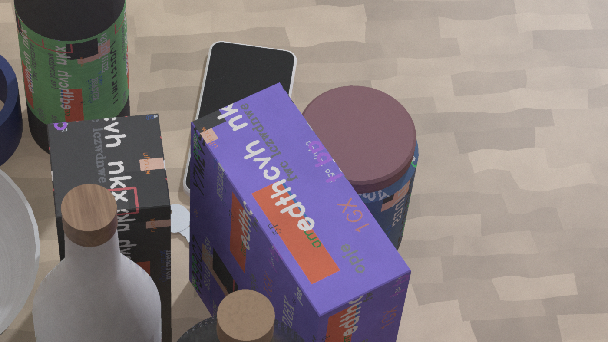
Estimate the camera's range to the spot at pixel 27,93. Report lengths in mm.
about 1330 mm
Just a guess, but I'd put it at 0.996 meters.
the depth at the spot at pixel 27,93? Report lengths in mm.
about 1330 mm
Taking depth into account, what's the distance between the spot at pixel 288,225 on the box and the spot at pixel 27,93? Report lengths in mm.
about 301 mm
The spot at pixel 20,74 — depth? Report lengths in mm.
about 1409 mm
